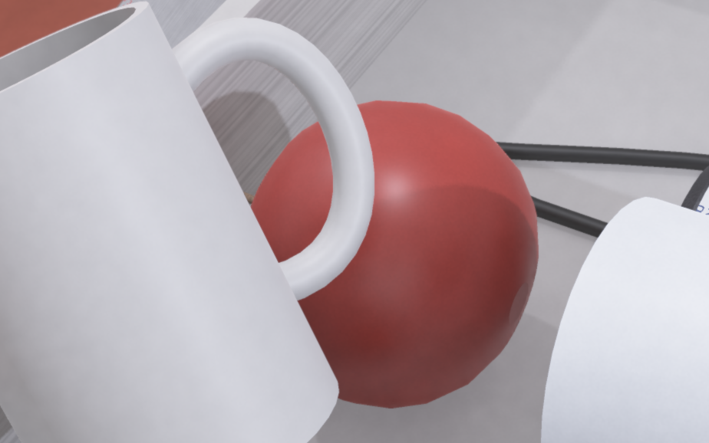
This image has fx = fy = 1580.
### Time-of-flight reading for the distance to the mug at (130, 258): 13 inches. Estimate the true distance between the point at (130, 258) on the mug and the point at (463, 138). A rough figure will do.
5 inches

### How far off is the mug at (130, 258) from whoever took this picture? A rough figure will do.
13 inches, as you mentioned.

